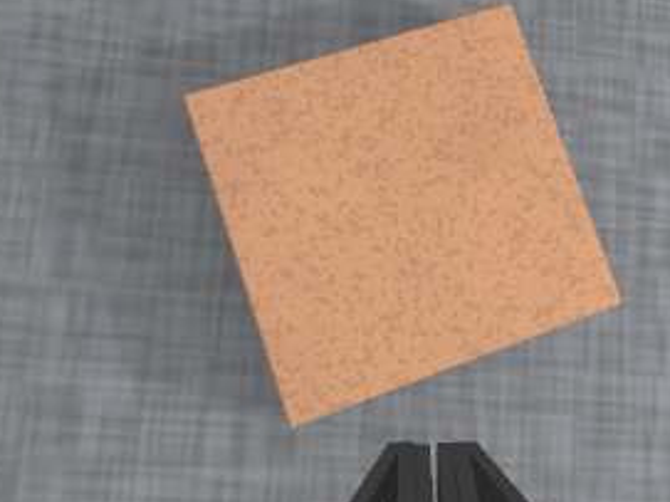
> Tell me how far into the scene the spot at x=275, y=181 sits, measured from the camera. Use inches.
about 10.7 inches
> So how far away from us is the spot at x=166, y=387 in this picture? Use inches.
about 11.8 inches
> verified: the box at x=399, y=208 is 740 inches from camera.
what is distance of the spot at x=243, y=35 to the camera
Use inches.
about 12.3 inches
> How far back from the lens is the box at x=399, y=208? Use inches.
It looks closer to 10.8 inches, so I'd double-check that 740 inches.
